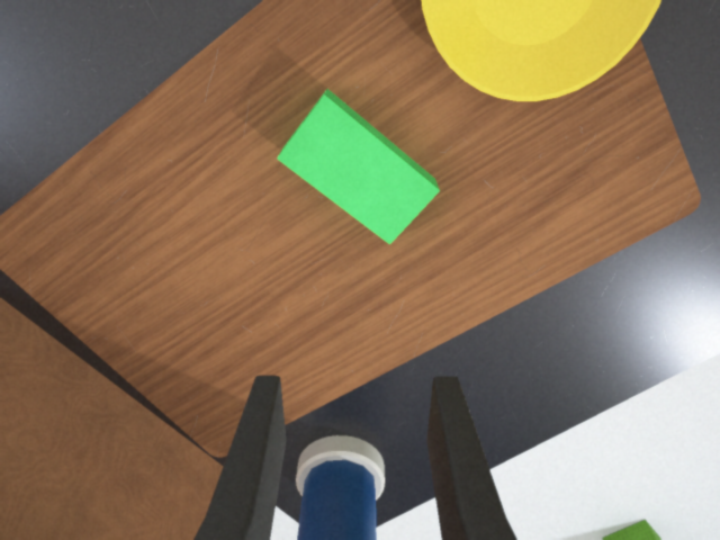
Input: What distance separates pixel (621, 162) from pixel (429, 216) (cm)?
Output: 14.6 centimetres
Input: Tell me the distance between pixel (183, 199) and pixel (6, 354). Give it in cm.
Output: 40.6 centimetres
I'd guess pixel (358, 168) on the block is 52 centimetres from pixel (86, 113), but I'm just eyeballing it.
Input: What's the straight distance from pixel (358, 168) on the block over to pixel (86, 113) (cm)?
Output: 20.1 centimetres
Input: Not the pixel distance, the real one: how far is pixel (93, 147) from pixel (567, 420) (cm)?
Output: 48.2 centimetres
